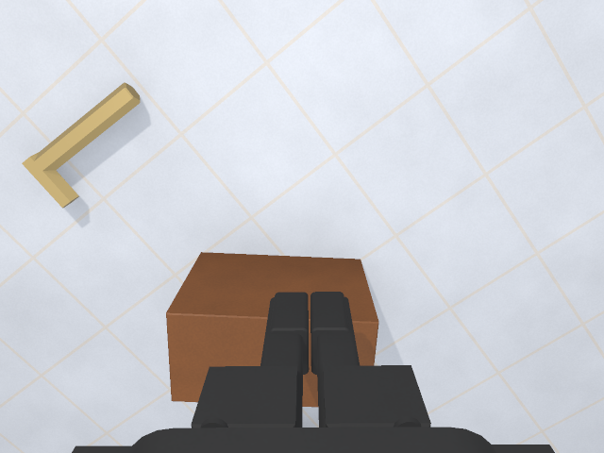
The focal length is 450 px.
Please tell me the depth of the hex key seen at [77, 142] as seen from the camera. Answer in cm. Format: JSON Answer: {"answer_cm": 18.6}
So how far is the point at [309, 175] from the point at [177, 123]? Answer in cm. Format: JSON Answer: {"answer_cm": 6}
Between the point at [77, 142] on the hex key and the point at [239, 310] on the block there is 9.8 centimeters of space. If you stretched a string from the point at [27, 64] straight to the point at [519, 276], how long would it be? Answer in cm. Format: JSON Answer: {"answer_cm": 23.4}
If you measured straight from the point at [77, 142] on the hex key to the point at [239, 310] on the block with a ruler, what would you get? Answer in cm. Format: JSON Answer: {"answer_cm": 9.8}
